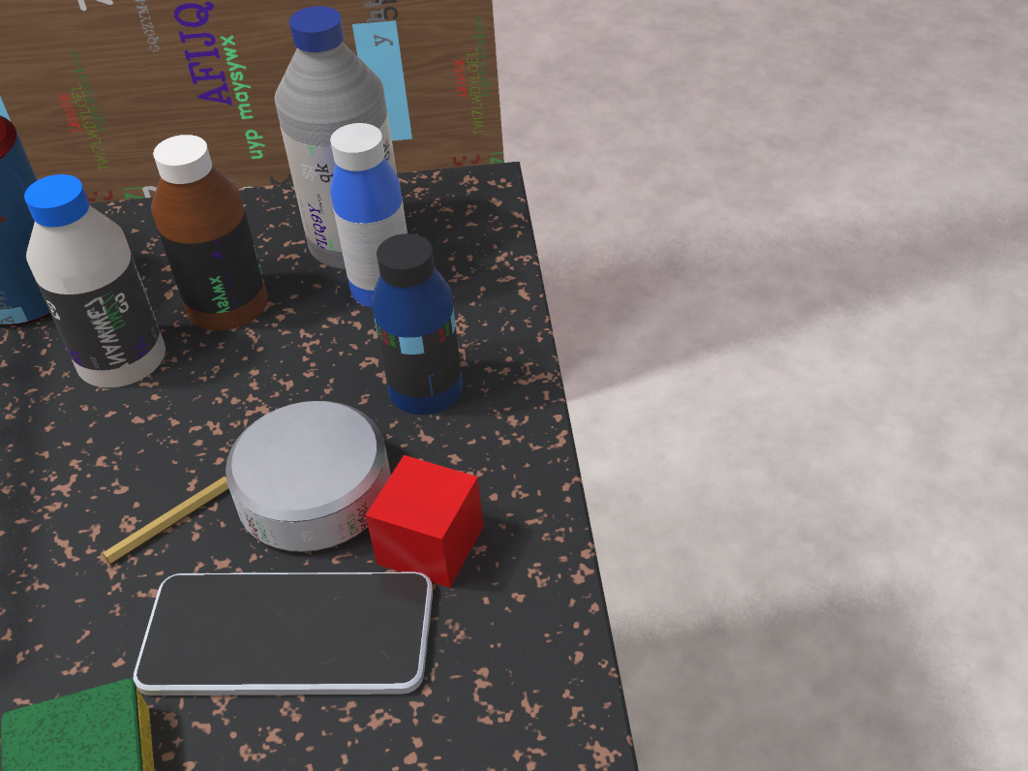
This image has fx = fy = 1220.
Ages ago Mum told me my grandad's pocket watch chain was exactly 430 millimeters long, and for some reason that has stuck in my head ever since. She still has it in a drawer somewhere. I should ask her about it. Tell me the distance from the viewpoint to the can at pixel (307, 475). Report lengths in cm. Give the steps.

Real size ≈ 8.2 cm
Edge pixels: (234, 501), (386, 451)
Size in the image = √((386 - 234)² + (501 - 451)²) = 160 px
Depth = focal length × real size / size in the image = 1220 × 8.2 / 160 = 62.5 cm
